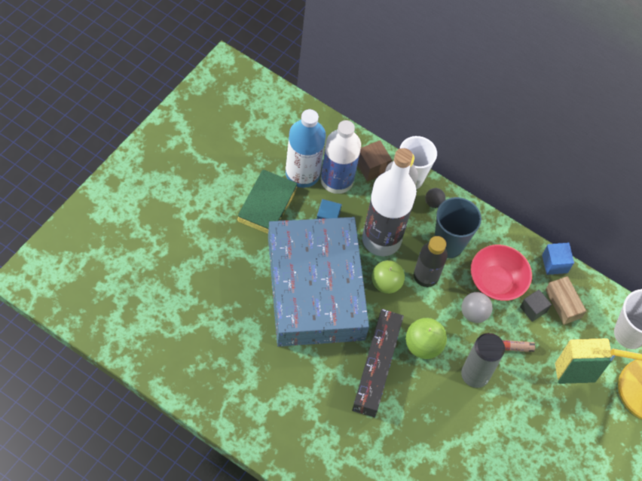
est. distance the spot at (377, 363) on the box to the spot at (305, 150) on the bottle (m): 0.4
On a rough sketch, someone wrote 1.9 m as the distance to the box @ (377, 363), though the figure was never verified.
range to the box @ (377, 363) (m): 2
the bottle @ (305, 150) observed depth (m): 2.1
